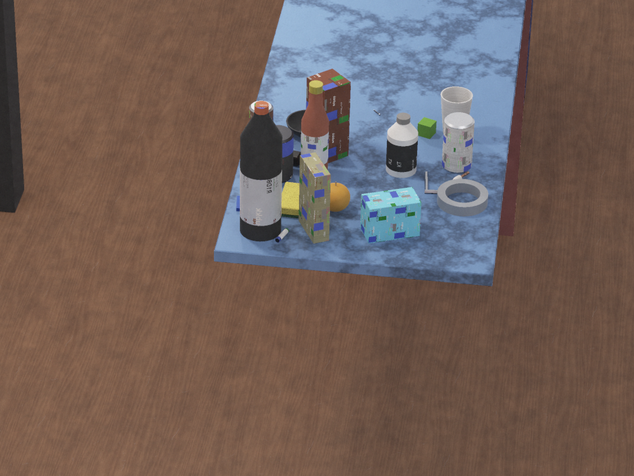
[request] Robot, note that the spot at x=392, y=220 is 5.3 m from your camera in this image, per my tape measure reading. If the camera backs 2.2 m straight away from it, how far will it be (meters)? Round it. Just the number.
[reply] 7.5
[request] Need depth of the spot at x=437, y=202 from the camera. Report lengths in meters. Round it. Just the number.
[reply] 5.4
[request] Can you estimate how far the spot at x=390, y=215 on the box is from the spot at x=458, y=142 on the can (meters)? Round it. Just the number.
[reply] 0.3
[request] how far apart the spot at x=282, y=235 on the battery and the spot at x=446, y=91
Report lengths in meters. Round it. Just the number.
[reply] 0.6
